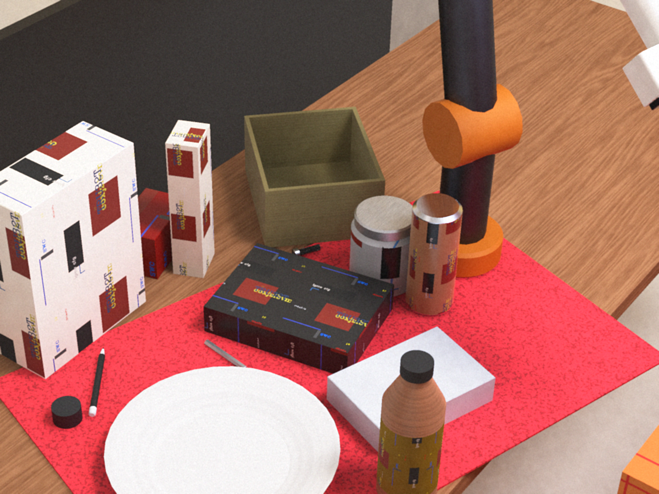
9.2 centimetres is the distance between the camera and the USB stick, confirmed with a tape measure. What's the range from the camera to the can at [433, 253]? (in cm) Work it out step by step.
Real span: about 5.2 cm
Opposite edges: (409, 252), (457, 256)
Apparent span = sqrt((457 - 409)^2 + (256 - 252)^2) = 48 px
Focal length: about 1320 px
Depth = focal length * real span / apparent span = 1320 * 5.2 / 48 = 143.0 cm
